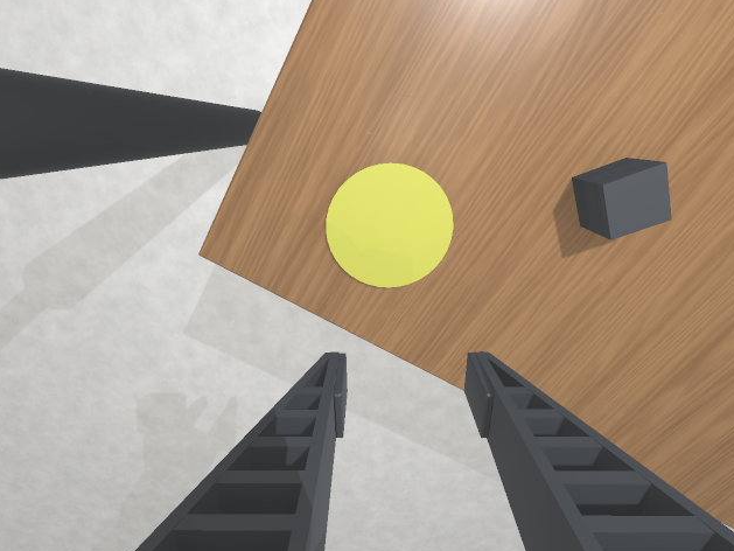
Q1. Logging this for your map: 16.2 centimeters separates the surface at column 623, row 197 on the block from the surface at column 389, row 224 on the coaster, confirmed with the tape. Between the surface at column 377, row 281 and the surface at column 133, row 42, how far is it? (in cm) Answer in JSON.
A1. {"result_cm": 112.9}

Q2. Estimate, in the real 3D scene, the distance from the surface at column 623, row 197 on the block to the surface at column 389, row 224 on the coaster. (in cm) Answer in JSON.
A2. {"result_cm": 16.2}

